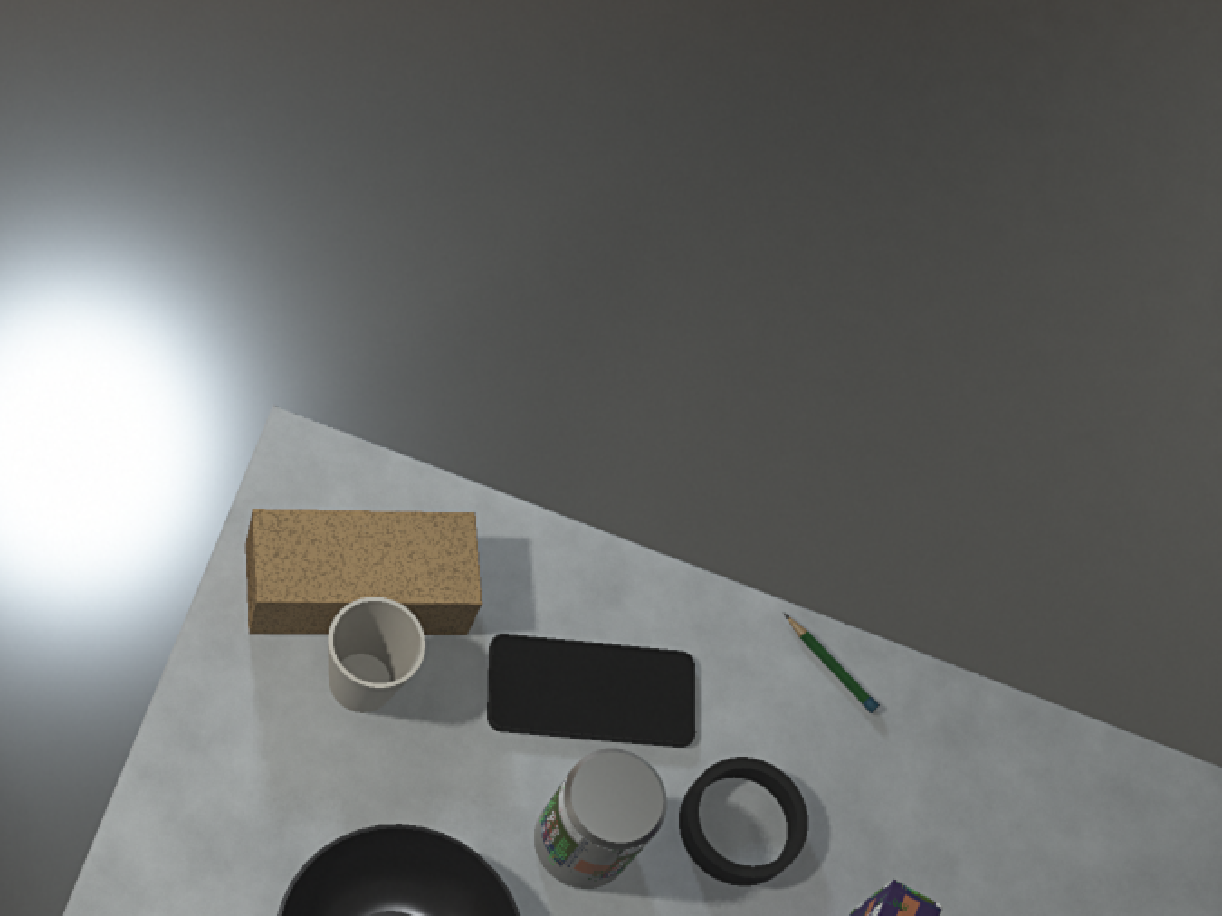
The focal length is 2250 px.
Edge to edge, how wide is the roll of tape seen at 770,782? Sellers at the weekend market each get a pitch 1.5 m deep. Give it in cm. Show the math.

Depth ≈ 166.8 cm
Edges: (697, 781), (789, 862)
Span in pixels = √((789 − 697)² + (862 − 781)²) = 123 px
Real span = depth × span in pixels ÷ focal length = 166.8 × 123 ÷ 2250 = 9.1 cm
